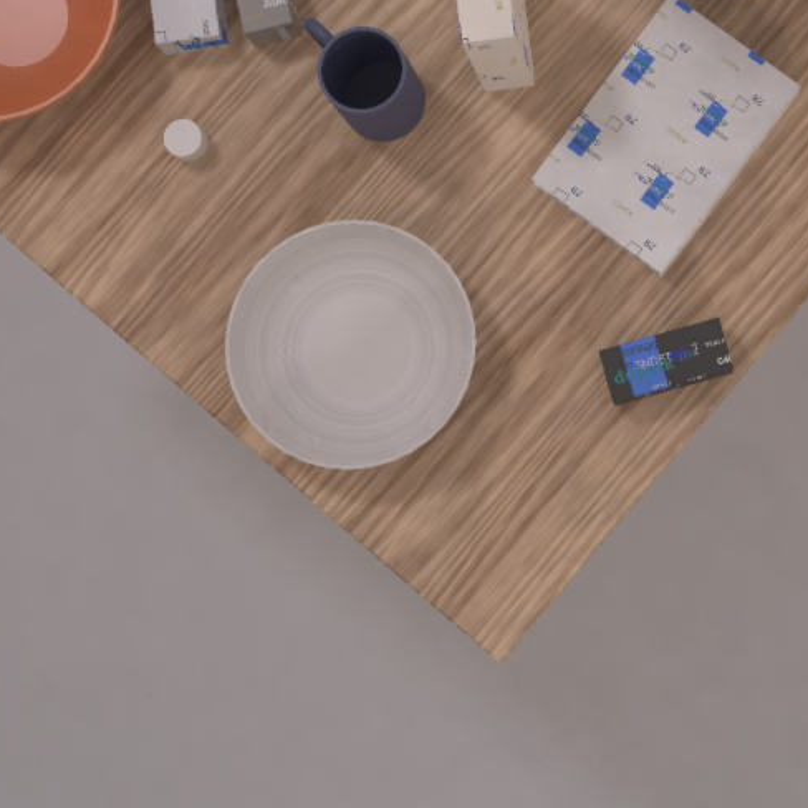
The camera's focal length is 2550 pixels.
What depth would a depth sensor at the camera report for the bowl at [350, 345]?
Somewhere near 1.94 m.
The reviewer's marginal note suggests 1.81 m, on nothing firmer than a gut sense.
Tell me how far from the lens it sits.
Estimated at 1.94 m.
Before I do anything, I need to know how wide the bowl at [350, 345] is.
I'd put it at 0.18 m.
